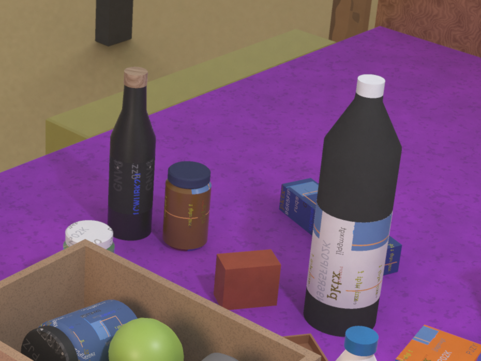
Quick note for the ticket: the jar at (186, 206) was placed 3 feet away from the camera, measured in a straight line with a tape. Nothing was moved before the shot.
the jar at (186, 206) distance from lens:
3 feet
